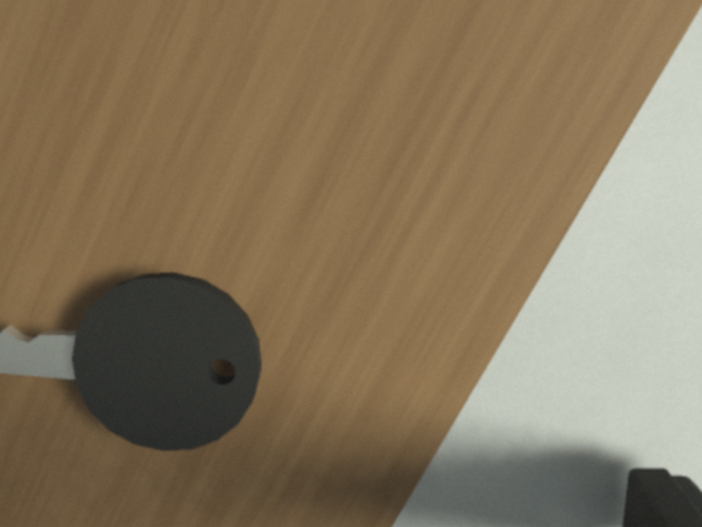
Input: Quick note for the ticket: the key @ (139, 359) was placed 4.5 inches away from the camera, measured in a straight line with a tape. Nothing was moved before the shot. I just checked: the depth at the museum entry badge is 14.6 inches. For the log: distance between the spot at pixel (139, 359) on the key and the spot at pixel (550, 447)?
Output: Around 2.7 inches
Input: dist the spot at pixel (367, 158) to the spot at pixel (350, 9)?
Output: Around 0.8 inches
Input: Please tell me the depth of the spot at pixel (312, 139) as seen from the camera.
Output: Around 4.3 inches
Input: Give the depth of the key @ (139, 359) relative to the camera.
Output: 4.5 inches
